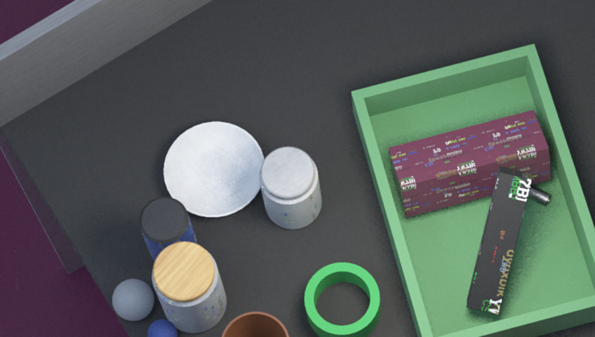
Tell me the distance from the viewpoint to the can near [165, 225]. approximately 278 centimetres
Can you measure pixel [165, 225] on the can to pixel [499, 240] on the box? approximately 44 centimetres
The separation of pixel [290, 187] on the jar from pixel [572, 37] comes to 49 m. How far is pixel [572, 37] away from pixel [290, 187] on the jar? I think there's been a mix-up: it looks like 49 centimetres, not 49 m.
